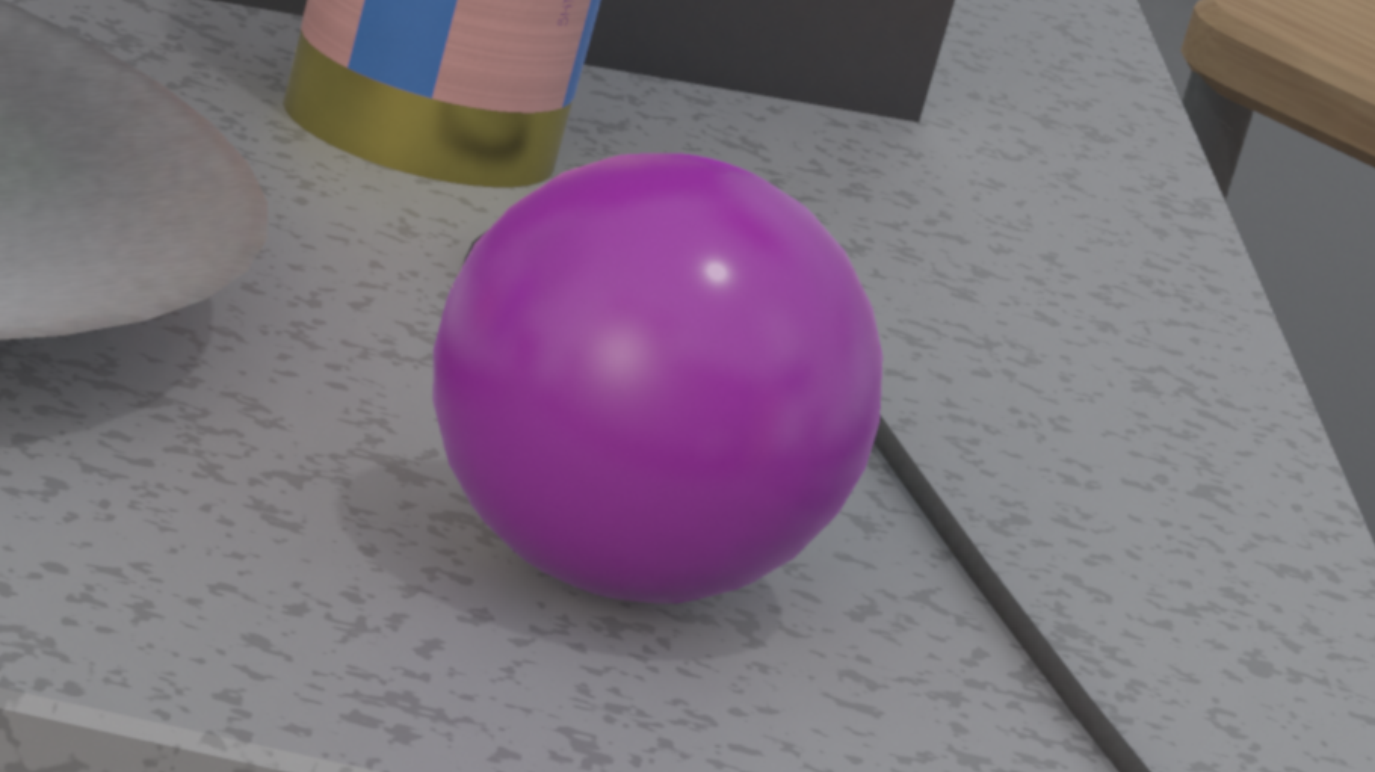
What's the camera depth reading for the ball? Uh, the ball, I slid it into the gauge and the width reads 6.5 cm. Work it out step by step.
Actual size ≈ 6.5 cm (your figure)
Endpoints: (499, 218), (816, 535)
Size in pixels = √((816 − 499)² + (535 − 218)²) = 448 px
Focal length ≈ 5010 px
Distance = focal length × actual size ÷ size in pixels = 5010 × 6.5 ÷ 448 = 72.7 cm
